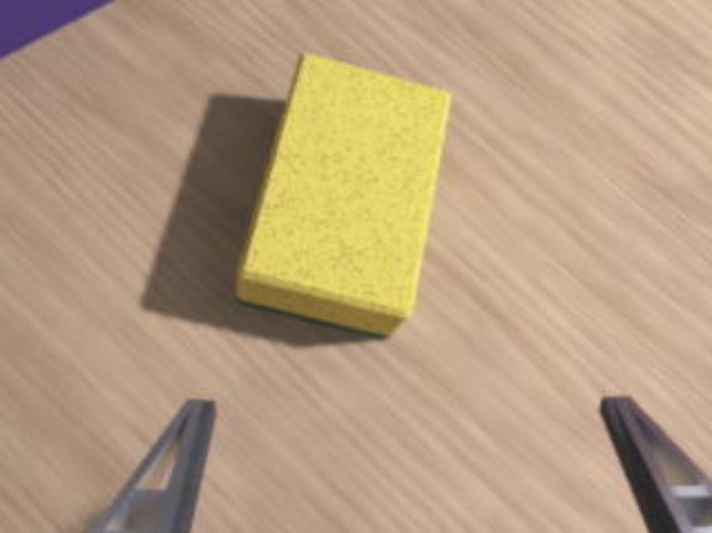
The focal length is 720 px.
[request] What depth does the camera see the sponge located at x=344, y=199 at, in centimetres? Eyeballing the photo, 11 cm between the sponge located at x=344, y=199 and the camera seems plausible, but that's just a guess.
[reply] Approx. 24.1 cm.
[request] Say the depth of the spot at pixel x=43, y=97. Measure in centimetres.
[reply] Approx. 27.3 cm.
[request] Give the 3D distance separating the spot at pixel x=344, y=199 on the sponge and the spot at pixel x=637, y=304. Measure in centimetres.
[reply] Approx. 13.1 cm.
